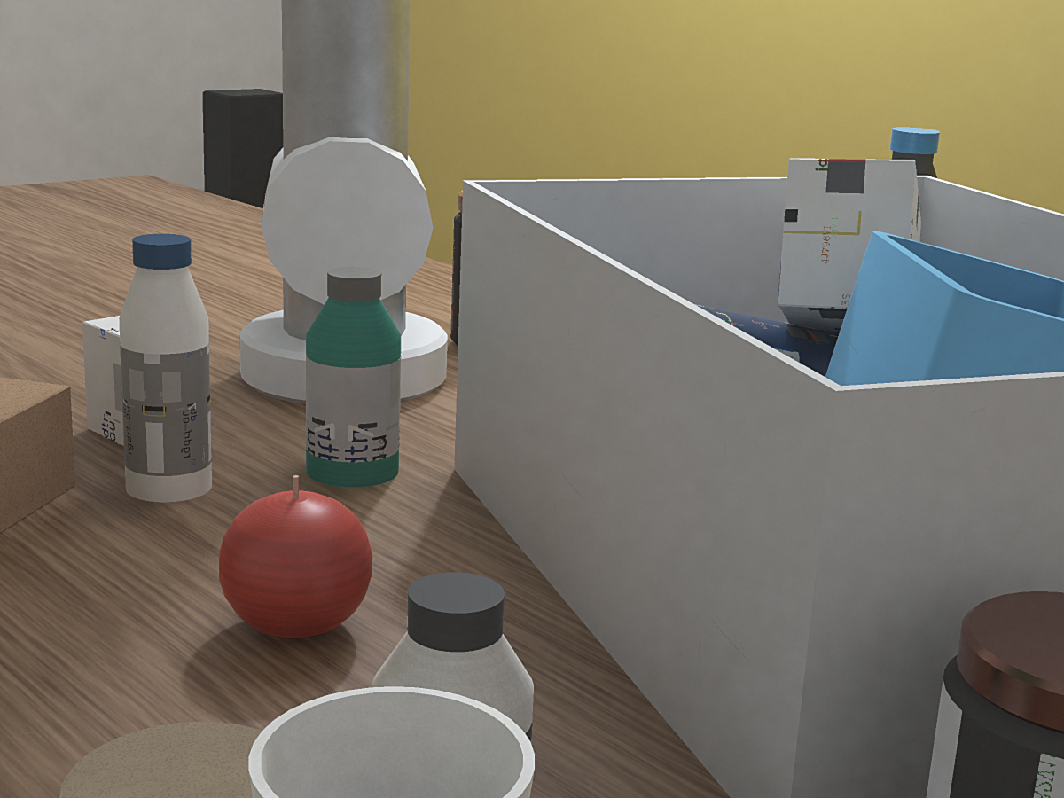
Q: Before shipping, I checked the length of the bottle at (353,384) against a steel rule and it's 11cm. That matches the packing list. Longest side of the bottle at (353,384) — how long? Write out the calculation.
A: True size = 11.0 cm (as stated)
So the length is 11.0 cm.
